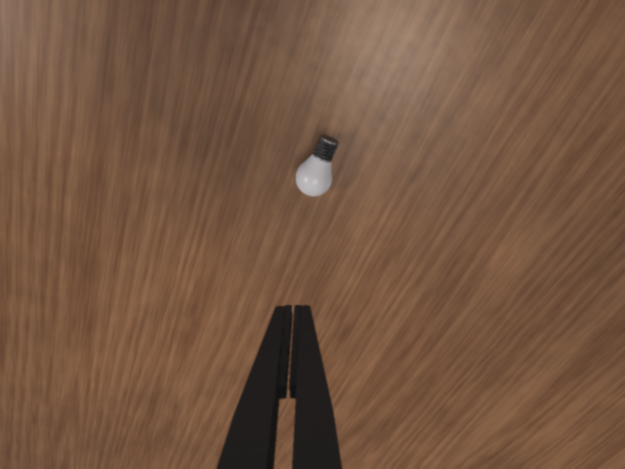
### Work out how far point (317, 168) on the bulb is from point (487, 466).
37.2 cm.

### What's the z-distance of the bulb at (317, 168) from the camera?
22.7 cm.

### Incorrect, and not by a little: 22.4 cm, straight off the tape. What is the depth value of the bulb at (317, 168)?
22.4 cm.

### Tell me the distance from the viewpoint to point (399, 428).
37.1 cm.

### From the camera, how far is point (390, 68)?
21.4 cm.

